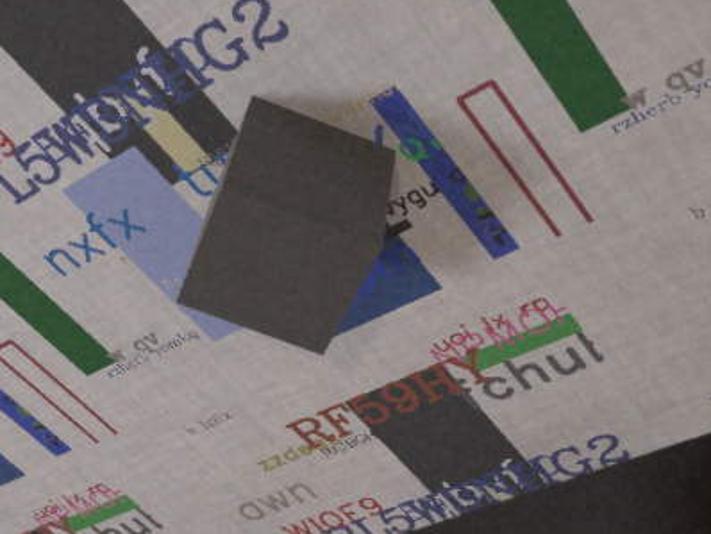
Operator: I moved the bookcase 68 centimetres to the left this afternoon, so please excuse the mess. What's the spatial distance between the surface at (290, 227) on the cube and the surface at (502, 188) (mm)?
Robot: Looks like 69 mm.
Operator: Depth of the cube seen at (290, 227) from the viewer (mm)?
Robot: The depth is 277 mm.
